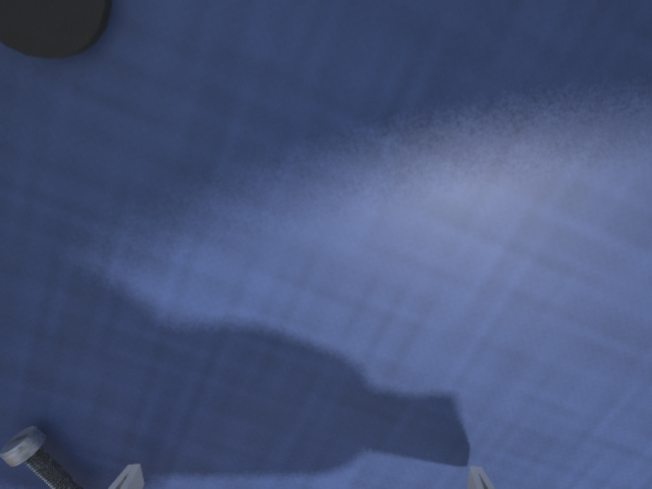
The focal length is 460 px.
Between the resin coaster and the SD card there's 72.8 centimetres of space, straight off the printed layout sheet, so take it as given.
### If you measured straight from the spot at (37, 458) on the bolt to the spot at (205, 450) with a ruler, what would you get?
4.2 centimetres

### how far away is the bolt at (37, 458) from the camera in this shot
12.4 centimetres

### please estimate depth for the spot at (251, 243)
10.5 centimetres

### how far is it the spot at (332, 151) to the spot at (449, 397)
7.2 centimetres

